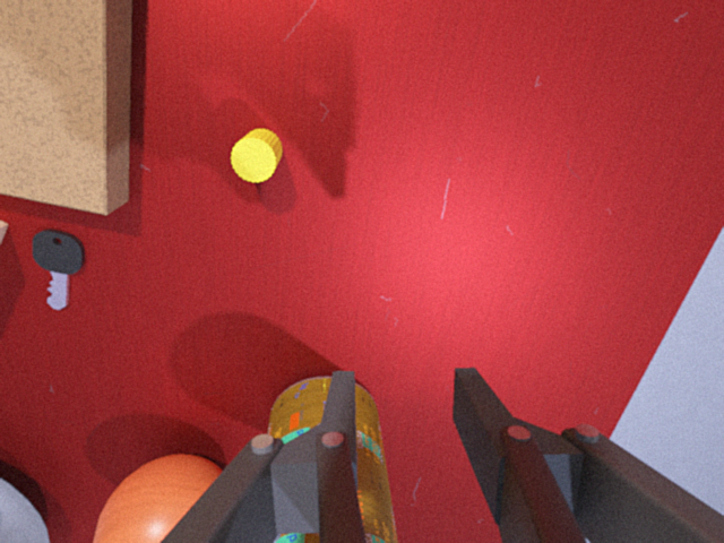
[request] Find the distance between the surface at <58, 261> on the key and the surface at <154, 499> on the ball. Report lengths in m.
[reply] 0.129 meters
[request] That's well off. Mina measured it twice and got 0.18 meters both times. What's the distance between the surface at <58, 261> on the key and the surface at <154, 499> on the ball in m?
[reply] 0.18 meters
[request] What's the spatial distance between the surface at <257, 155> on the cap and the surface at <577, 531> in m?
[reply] 0.206 meters
